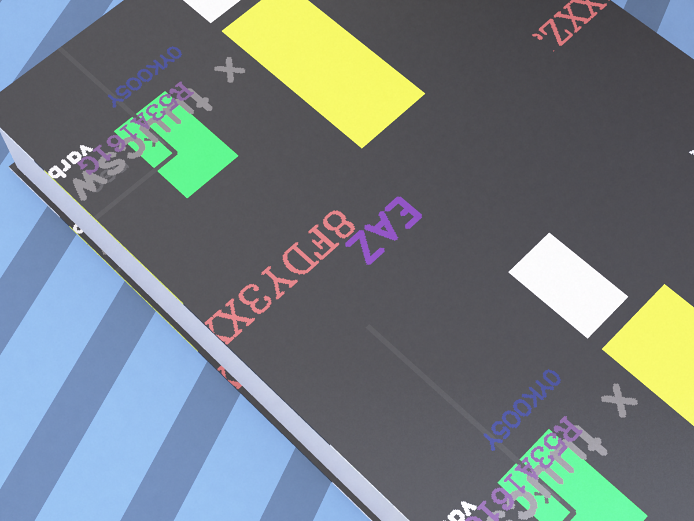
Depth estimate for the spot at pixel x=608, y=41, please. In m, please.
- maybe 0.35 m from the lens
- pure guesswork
0.305 m
